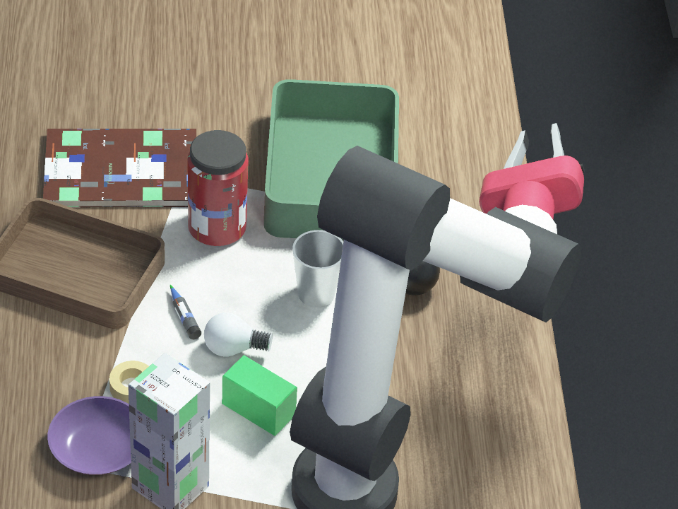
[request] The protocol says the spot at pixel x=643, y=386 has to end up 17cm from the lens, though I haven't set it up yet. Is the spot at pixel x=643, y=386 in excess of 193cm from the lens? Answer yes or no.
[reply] yes
